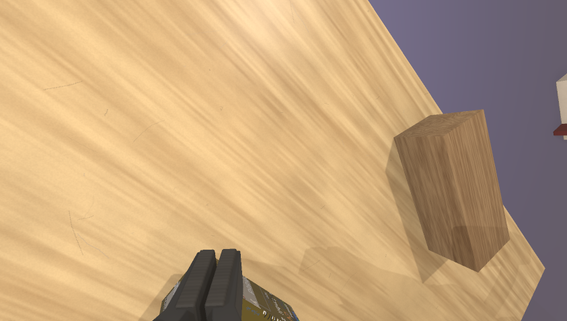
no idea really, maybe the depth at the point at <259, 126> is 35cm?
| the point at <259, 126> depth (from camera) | 15cm |
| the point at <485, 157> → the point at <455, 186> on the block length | 4cm |
